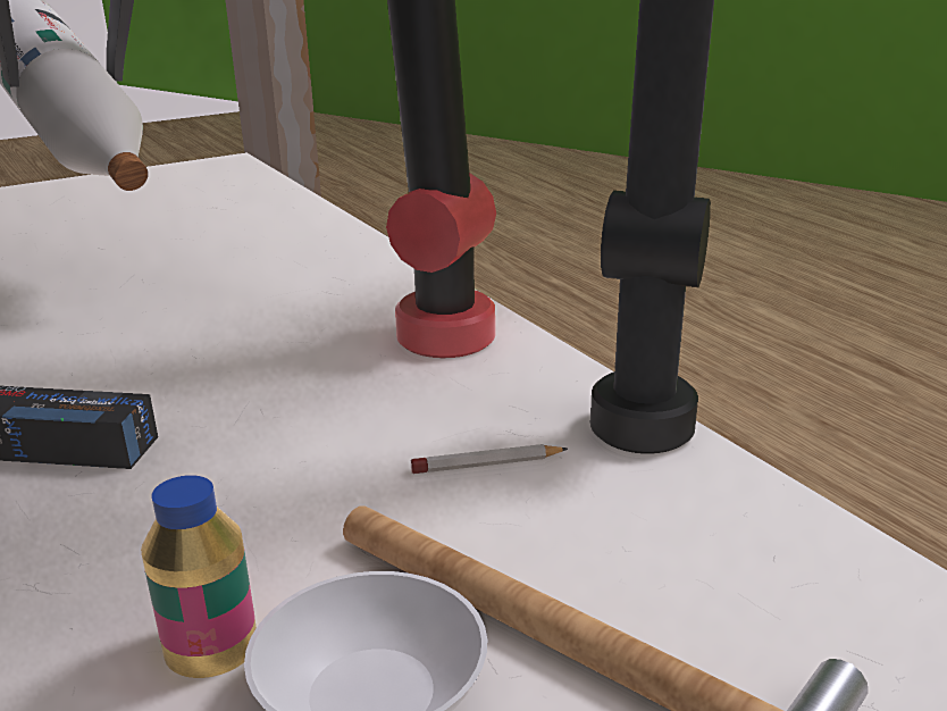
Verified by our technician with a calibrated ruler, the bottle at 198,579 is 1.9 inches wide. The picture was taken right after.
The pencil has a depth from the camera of 27.8 inches.
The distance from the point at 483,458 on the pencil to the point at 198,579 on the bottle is 10.1 inches.
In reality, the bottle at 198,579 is 1.9 inches wide.
